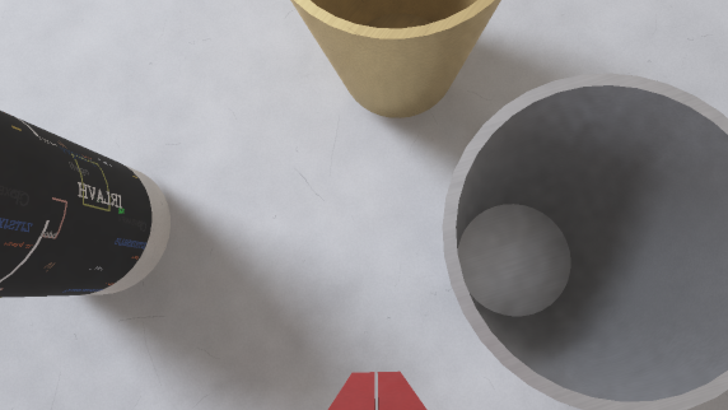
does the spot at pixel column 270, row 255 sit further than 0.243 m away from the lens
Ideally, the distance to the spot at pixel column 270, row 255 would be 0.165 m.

nope

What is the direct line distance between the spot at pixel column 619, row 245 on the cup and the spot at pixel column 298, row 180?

The Euclidean distance from the spot at pixel column 619, row 245 on the cup to the spot at pixel column 298, row 180 measures 0.13 m.

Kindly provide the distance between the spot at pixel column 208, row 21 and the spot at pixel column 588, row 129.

The distance from the spot at pixel column 208, row 21 to the spot at pixel column 588, row 129 is 0.182 m.

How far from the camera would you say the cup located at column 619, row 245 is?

The camera sees the cup located at column 619, row 245 at a depth of 0.146 m.

